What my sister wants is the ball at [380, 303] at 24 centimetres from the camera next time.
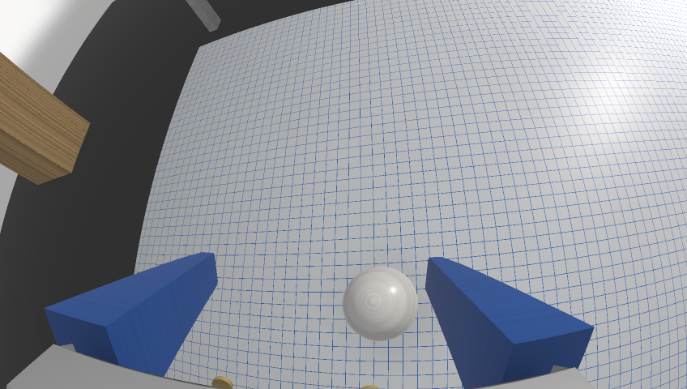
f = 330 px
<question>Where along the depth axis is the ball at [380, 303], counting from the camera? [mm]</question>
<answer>around 207 mm</answer>
